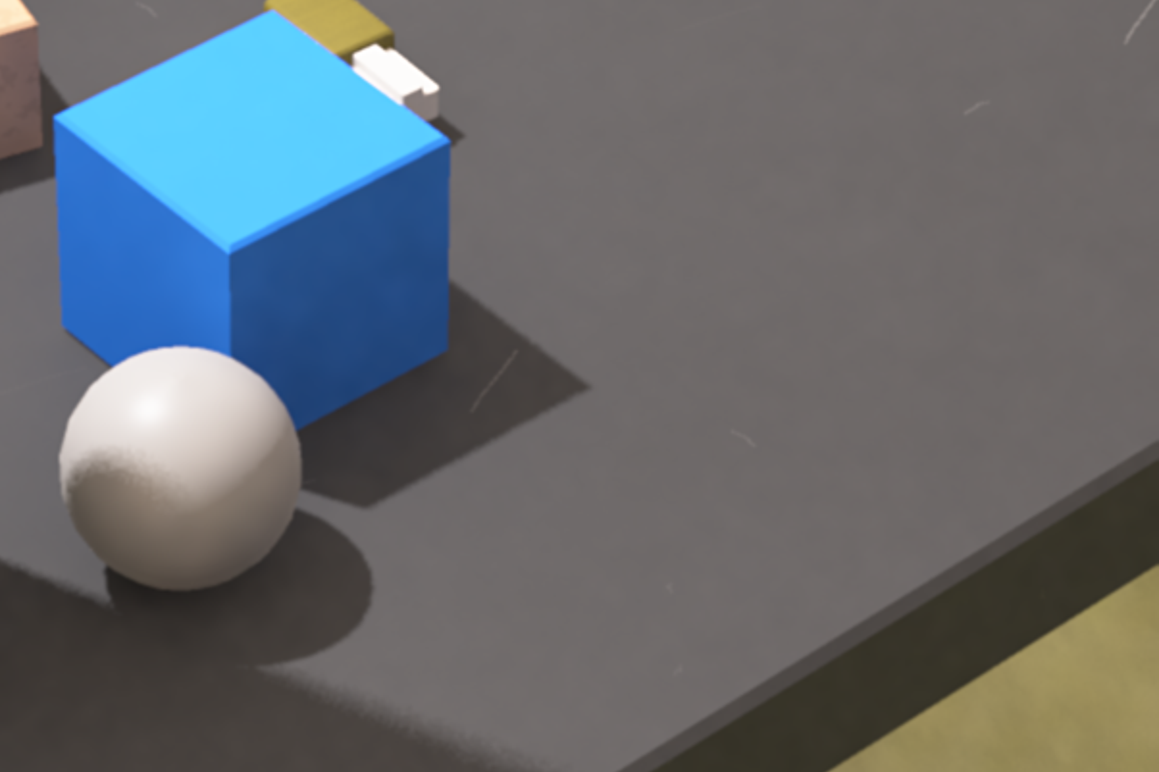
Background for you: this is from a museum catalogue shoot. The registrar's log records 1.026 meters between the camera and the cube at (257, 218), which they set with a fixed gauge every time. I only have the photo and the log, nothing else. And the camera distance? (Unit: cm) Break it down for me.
Depth ≈ 102.6 cm (from the question)
Answer: 102.6 cm
